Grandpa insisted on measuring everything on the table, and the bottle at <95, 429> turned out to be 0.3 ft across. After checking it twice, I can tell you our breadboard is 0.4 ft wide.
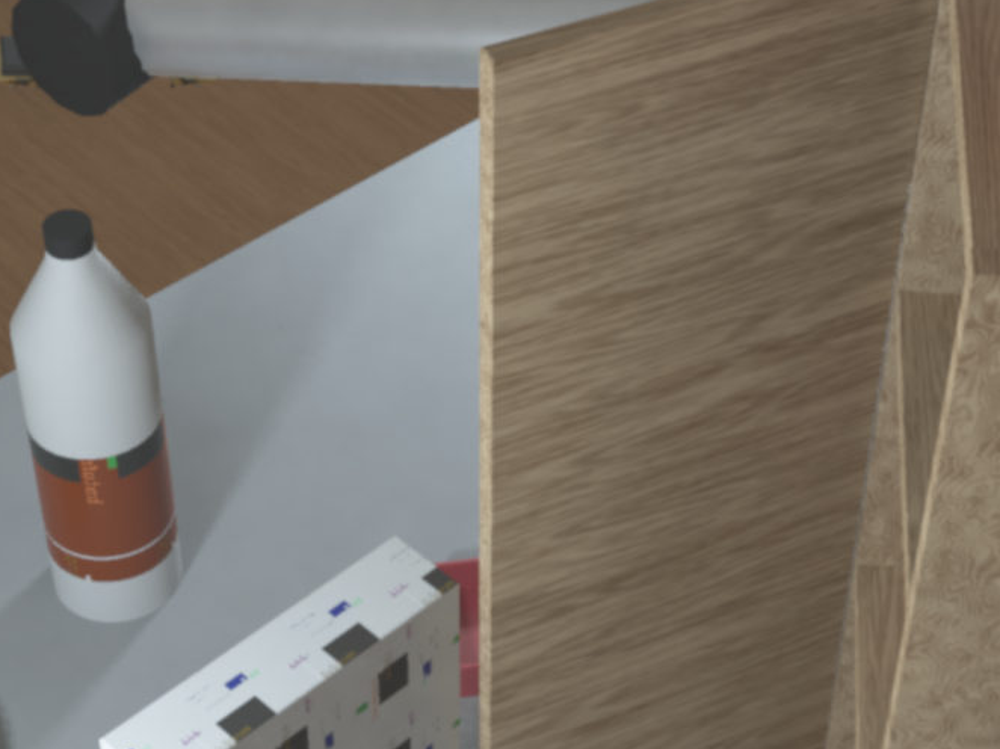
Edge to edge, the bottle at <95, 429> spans 0.3 ft.
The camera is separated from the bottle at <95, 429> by 5.5 ft.
